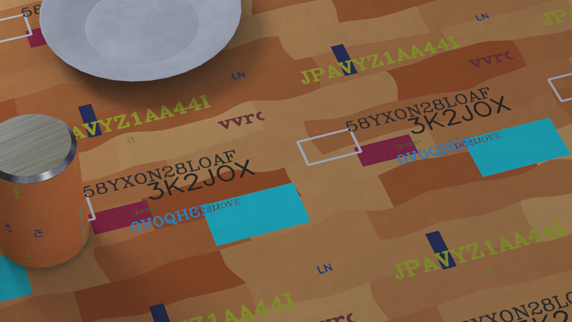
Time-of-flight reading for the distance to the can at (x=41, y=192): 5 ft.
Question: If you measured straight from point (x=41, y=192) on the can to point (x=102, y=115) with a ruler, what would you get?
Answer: 0.7 ft

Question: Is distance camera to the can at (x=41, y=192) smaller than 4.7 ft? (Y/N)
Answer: N

